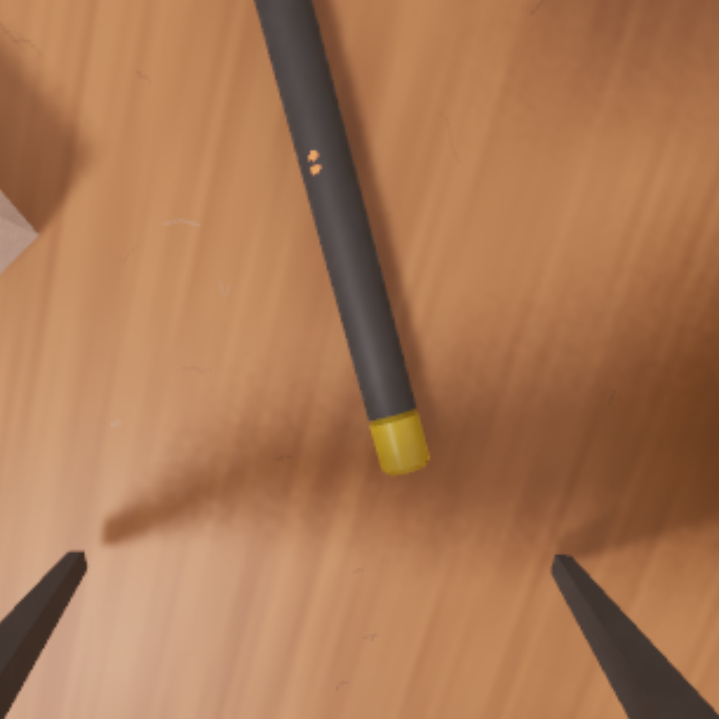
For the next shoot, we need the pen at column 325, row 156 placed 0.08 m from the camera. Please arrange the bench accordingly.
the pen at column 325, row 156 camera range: 0.09 m
